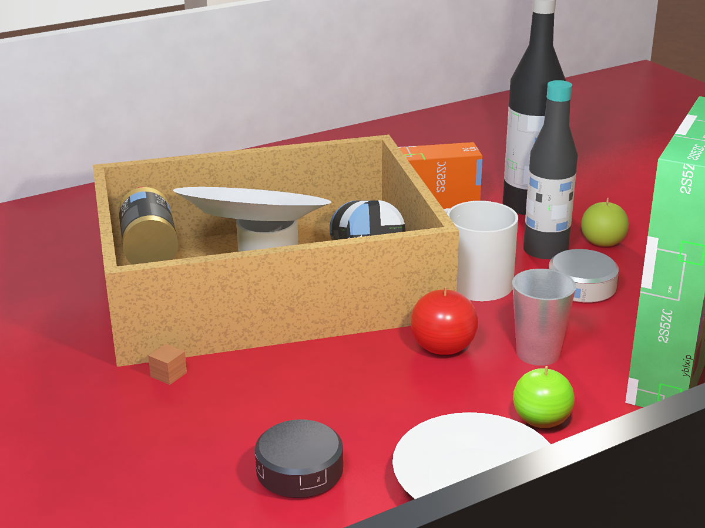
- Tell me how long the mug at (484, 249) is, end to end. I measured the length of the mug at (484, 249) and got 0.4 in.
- That 0.4 in doesn't fit this picture. I'd estimate 0.4 ft.
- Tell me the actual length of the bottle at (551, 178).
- 0.8 ft
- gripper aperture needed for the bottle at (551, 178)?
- 0.2 ft
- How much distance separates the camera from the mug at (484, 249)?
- 4.4 ft
